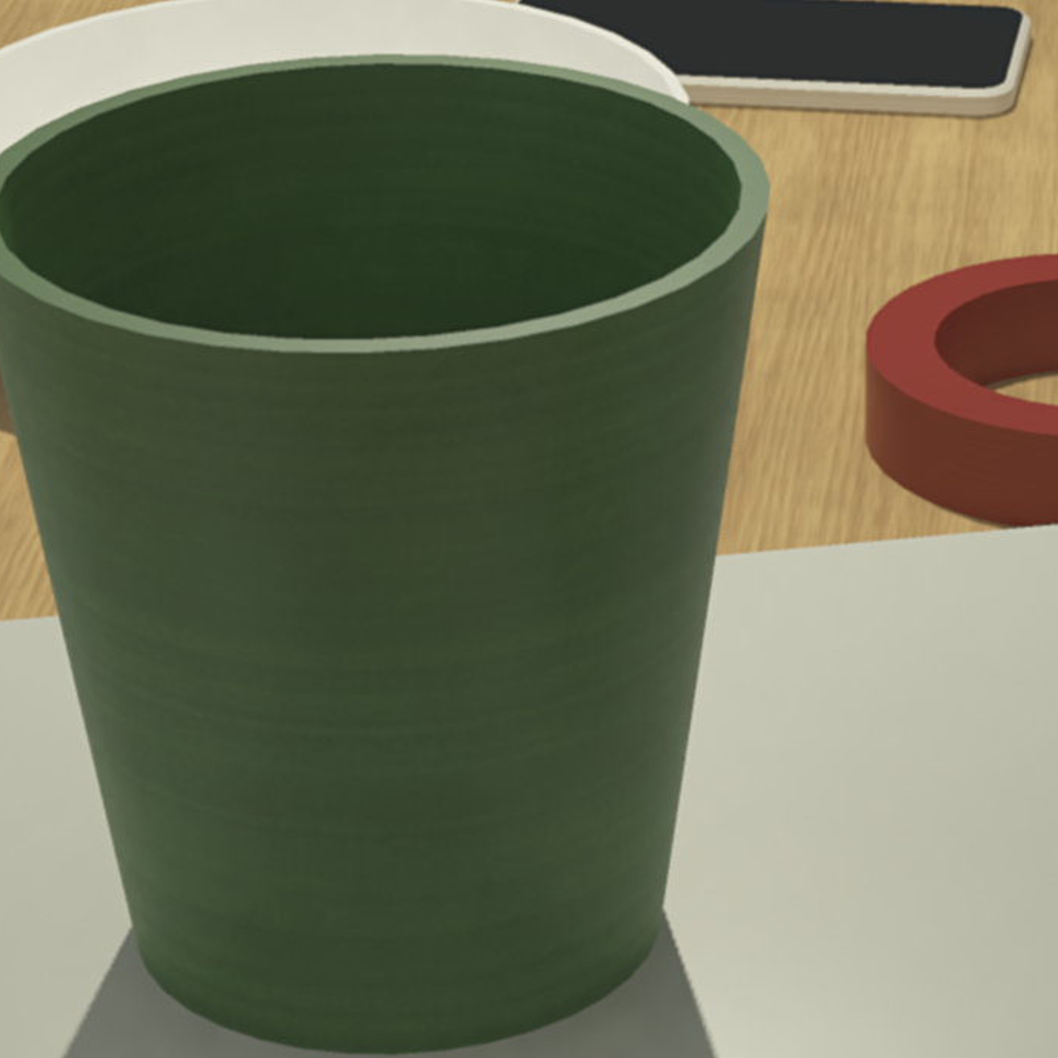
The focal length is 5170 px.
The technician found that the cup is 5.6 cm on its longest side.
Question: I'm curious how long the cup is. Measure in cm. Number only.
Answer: 5.6

